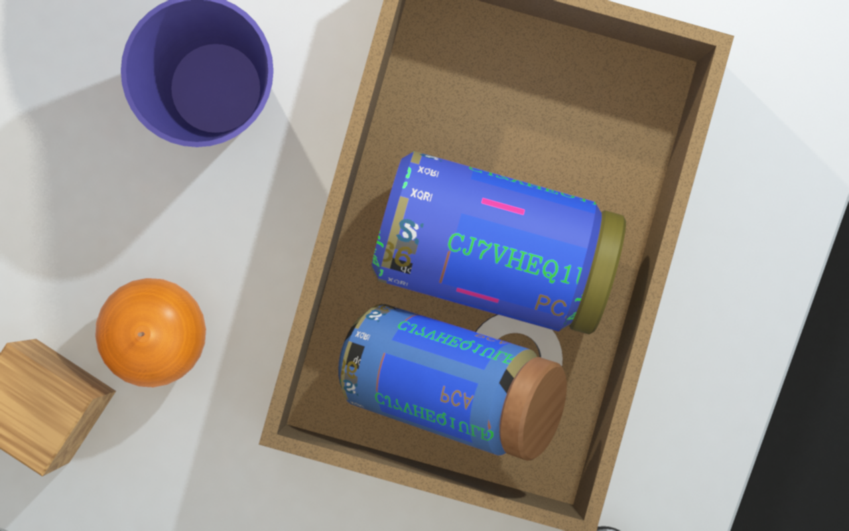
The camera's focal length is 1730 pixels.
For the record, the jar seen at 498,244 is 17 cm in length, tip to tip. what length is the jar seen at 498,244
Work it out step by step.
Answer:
Actual span ≈ 17.0 cm, as given
There's nothing to calculate: the length is 17.0 cm.
